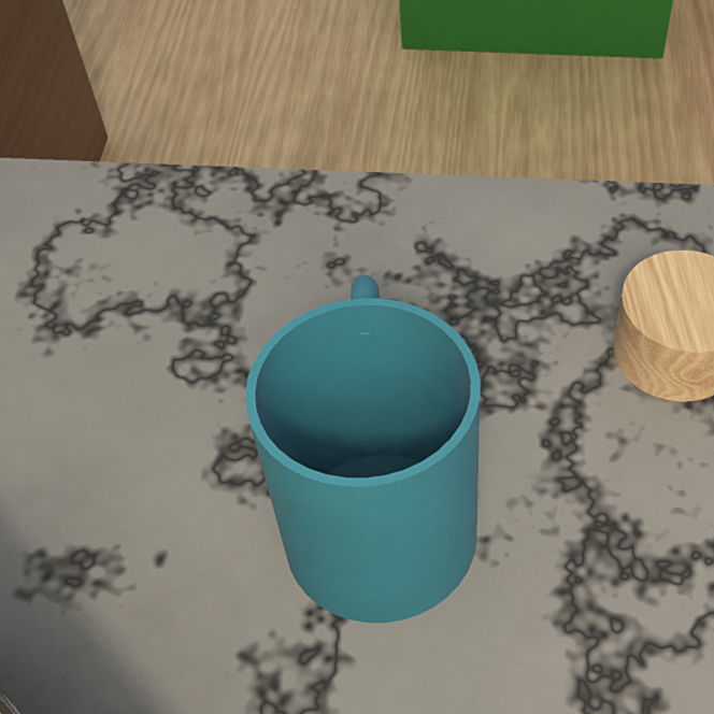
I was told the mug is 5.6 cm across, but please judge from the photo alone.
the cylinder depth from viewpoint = 45.3 cm
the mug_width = 7 cm
